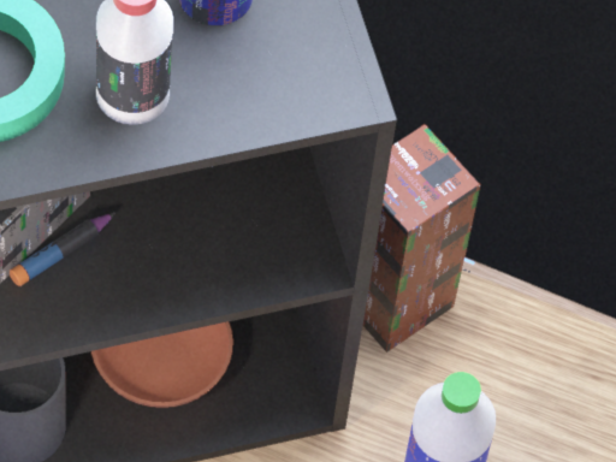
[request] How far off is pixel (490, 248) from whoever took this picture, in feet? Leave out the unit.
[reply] 11
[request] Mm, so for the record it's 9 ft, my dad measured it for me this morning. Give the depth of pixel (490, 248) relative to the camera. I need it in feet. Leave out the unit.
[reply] 9
